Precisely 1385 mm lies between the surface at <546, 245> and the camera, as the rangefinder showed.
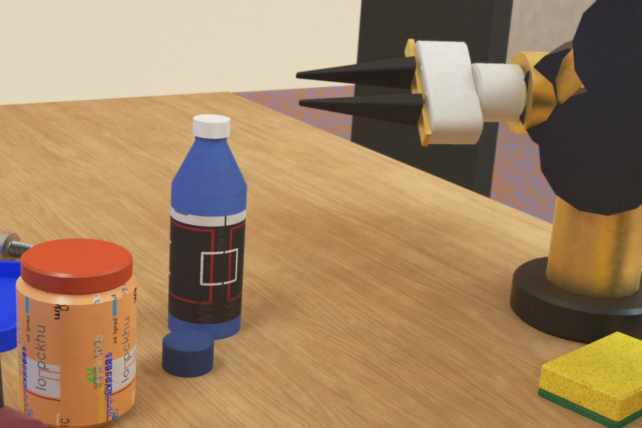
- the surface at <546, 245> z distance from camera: 1385 mm
